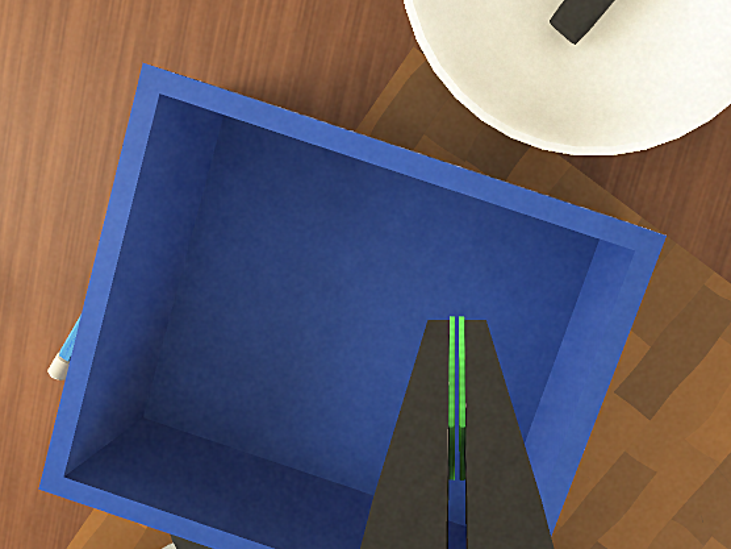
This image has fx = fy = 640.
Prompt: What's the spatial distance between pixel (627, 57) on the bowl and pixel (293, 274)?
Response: 0.165 m

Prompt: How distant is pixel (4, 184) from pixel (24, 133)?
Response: 0.025 m

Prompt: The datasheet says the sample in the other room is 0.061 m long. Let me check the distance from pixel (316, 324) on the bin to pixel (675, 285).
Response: 0.155 m

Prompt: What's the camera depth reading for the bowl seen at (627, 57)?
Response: 0.244 m

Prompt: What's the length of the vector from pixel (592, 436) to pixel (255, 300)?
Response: 0.159 m

